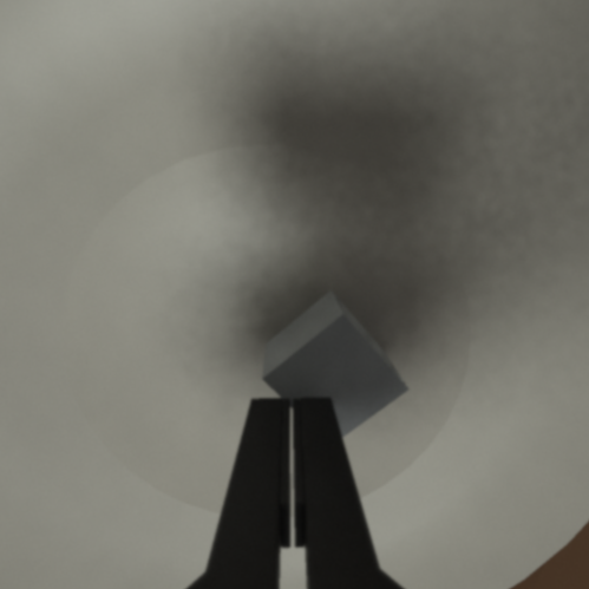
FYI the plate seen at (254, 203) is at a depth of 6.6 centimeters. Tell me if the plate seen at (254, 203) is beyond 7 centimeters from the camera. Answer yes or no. No
